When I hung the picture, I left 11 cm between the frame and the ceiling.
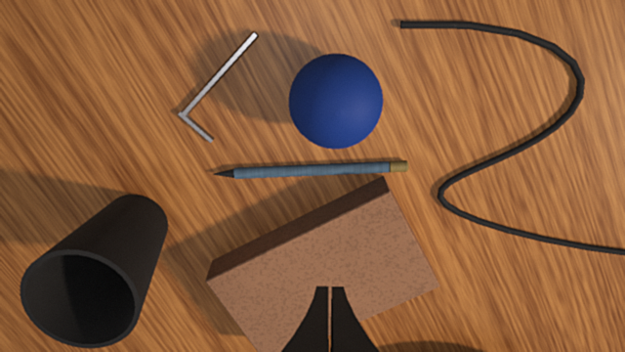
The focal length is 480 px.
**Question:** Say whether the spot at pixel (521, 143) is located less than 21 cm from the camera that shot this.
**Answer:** No.

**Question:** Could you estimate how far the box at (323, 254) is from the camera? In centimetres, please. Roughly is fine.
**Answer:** 33

